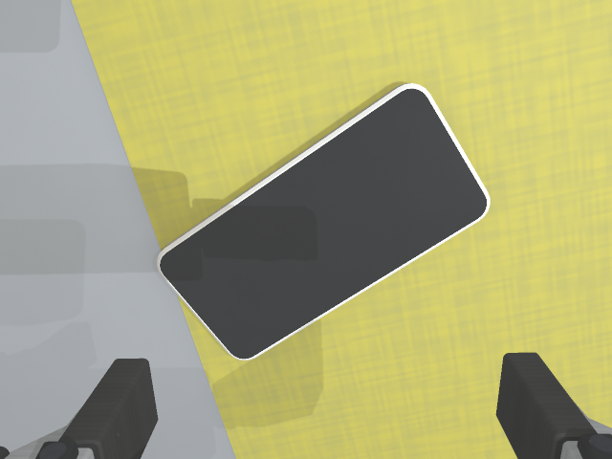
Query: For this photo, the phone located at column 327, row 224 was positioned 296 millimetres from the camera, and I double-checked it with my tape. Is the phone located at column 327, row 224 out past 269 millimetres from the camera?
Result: Yes.
